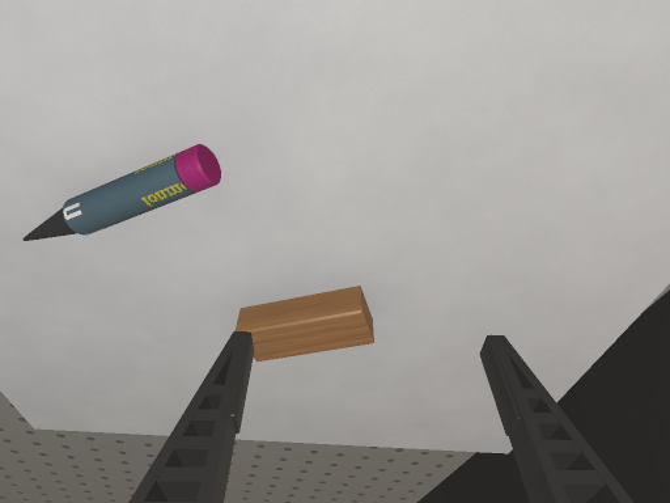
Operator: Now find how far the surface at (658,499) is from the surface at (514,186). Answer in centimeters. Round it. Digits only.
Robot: 59
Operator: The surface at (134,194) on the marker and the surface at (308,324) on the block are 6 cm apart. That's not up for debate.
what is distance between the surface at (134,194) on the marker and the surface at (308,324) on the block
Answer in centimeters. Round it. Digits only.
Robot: 6
